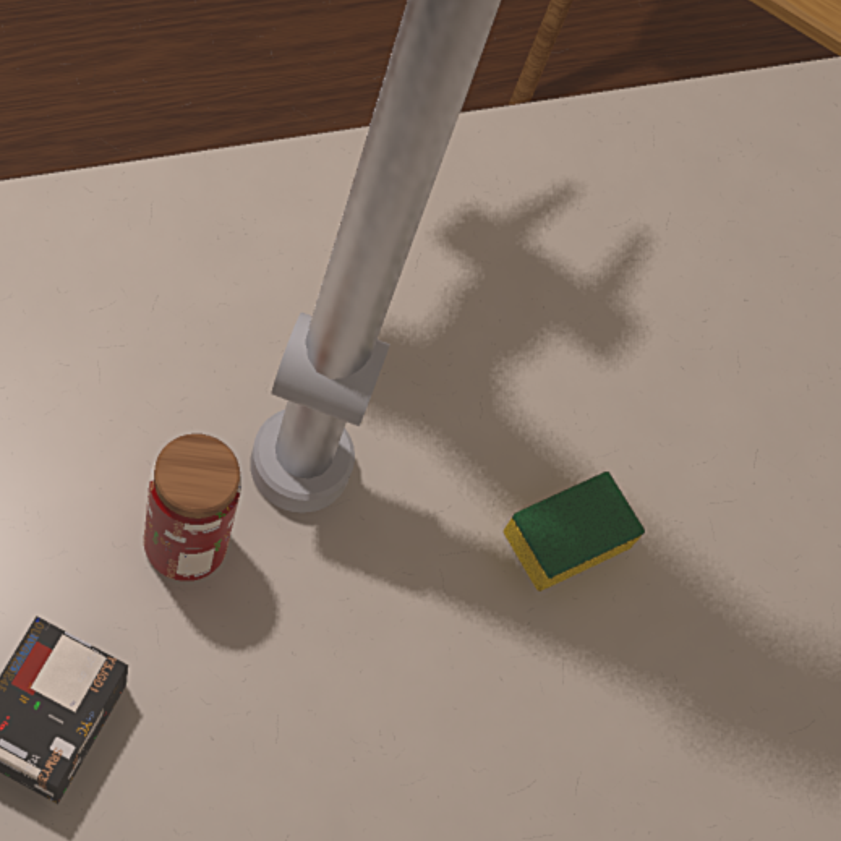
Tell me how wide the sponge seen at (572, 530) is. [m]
0.065
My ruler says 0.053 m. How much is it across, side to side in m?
0.053
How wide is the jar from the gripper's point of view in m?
0.053
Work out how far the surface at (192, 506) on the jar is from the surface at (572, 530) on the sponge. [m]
0.275
